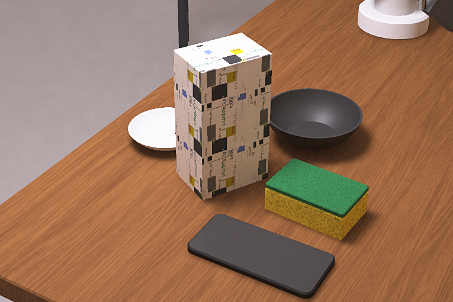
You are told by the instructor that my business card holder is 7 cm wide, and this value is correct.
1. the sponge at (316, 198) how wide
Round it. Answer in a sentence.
The true width of the sponge at (316, 198) is 7 cm.
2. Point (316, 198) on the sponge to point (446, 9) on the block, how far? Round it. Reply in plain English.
Straight-line distance, point (316, 198) on the sponge to point (446, 9) on the block: 25 cm.
